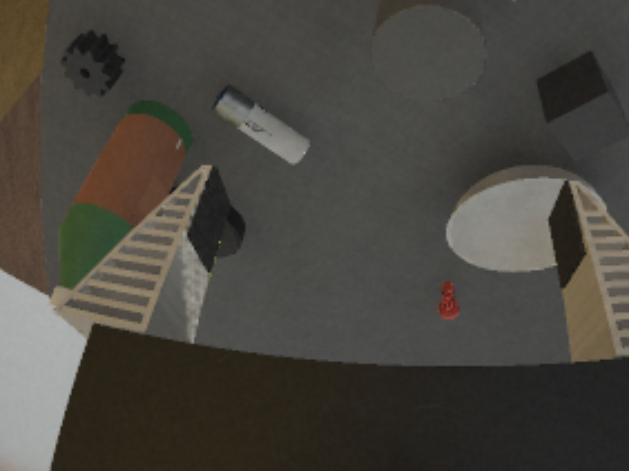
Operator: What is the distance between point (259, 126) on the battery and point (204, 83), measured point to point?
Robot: about 51 millimeters
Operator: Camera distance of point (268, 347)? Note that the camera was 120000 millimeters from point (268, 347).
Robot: 120000 millimeters can't be right. It looks like about 748 millimeters.
